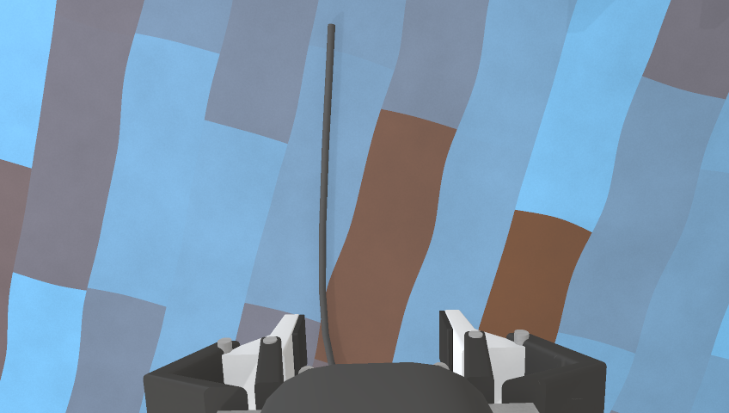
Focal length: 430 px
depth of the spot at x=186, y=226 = 25 centimetres
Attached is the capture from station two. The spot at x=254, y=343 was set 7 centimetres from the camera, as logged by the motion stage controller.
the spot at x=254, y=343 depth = 7 centimetres
